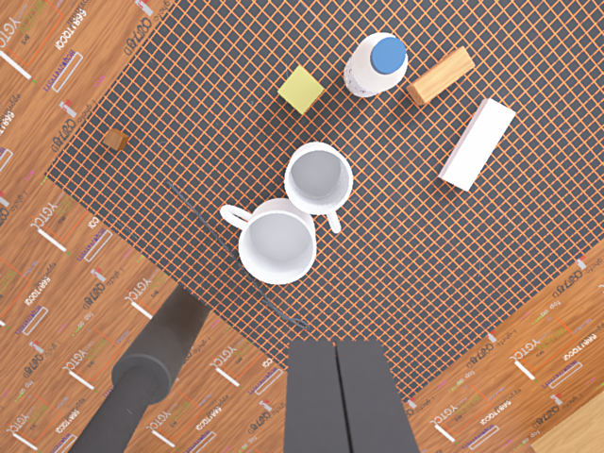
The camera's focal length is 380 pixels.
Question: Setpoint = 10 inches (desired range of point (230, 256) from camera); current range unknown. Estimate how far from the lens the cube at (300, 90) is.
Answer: 17 inches

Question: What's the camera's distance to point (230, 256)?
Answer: 21 inches

